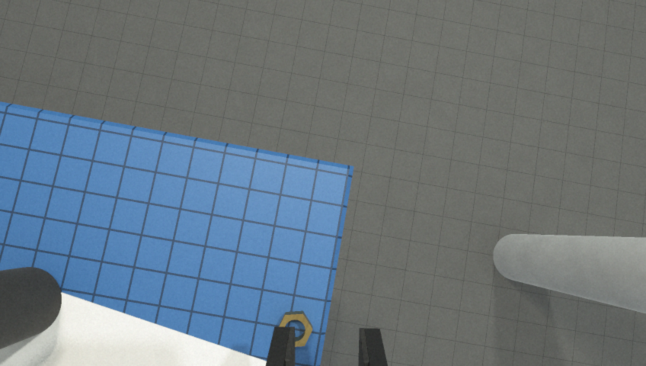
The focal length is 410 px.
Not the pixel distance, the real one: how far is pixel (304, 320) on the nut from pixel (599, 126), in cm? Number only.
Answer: 90.5
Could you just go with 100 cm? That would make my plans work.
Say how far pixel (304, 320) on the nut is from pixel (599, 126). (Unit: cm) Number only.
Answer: 90.5
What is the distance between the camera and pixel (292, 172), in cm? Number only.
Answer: 18.2
